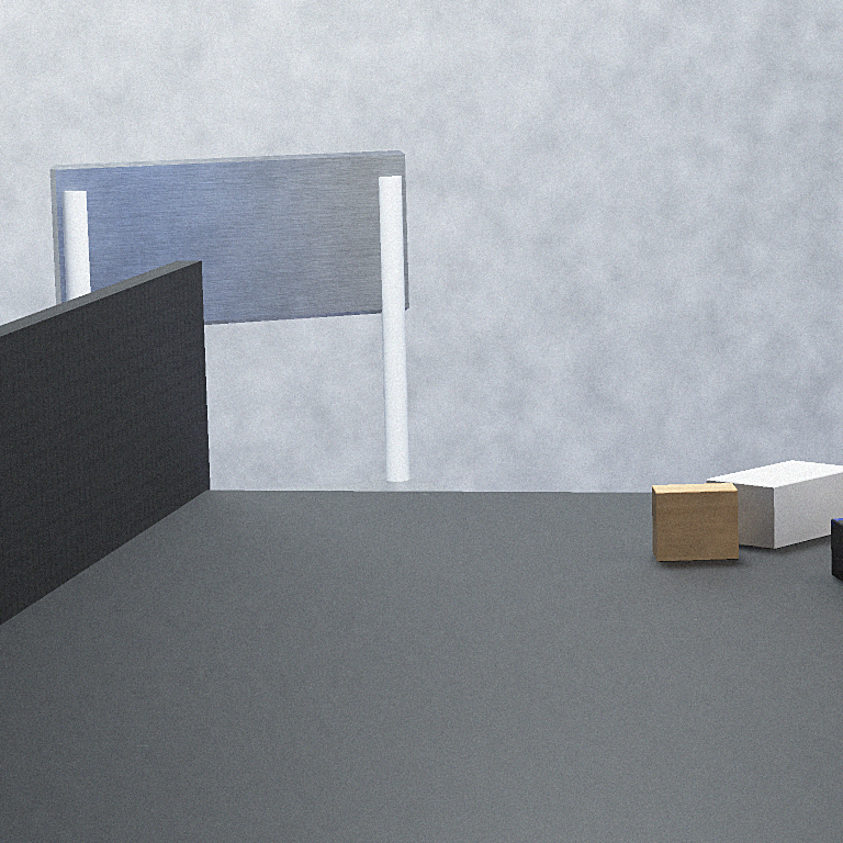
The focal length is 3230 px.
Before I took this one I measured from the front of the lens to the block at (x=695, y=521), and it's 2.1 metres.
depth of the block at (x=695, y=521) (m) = 2.1
